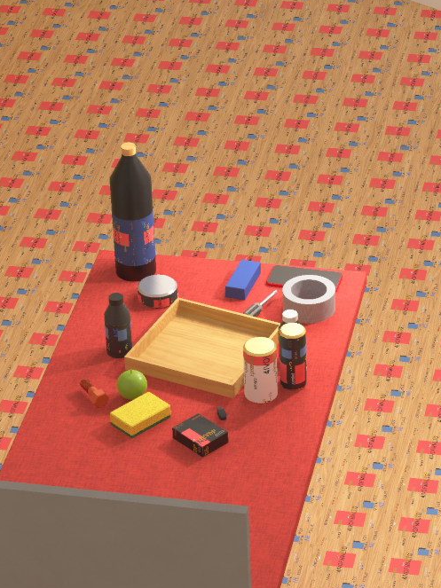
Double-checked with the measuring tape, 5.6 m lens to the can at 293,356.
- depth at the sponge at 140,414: 5.54 m
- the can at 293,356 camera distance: 5.6 m
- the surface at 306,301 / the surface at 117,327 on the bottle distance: 0.47 m
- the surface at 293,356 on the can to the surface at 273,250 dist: 2.23 m
